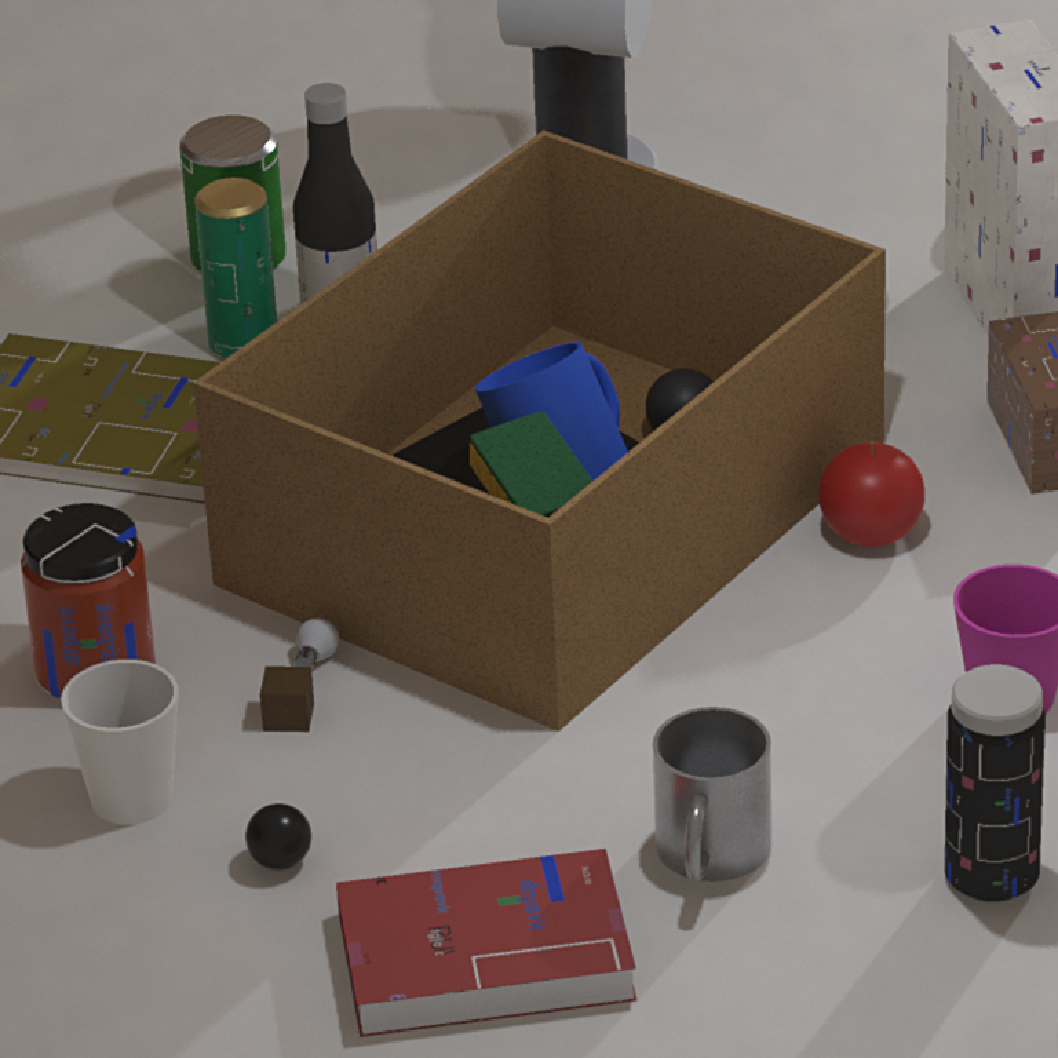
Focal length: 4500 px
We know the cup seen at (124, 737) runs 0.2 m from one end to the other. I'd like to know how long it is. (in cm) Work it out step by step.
True size ≈ 20.0 cm (as stated)
Answer: 20.0 cm
